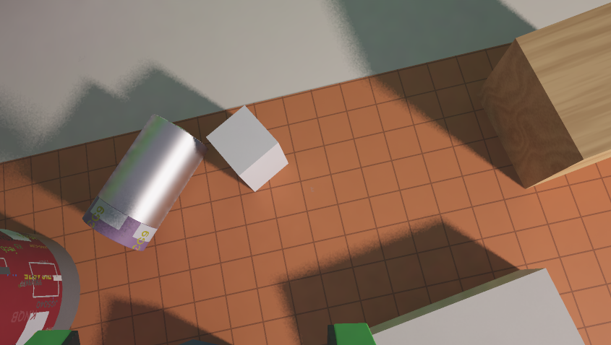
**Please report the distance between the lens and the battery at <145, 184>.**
Maybe 8.1 in.

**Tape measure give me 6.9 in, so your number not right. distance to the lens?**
It's 6.9 in away.

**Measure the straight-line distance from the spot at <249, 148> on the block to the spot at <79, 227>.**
Straight line: 3.7 in.

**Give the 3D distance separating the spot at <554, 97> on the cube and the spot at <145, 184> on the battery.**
It comes to 6 in.

